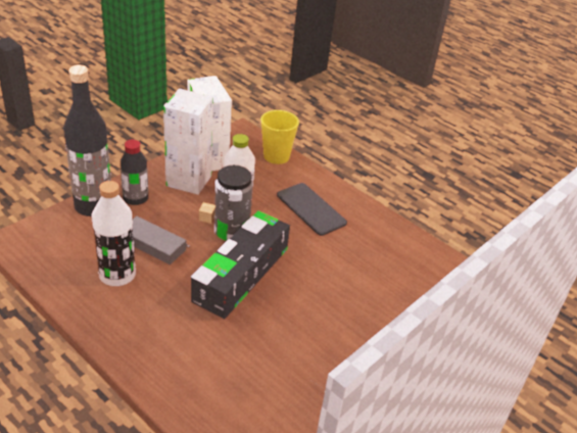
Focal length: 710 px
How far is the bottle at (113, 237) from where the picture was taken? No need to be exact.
~118 centimetres
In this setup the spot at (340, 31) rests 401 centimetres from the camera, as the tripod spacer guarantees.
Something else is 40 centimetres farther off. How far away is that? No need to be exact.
441 centimetres
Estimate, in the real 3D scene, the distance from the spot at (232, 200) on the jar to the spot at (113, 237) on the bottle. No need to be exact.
~23 centimetres
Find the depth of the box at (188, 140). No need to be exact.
~139 centimetres
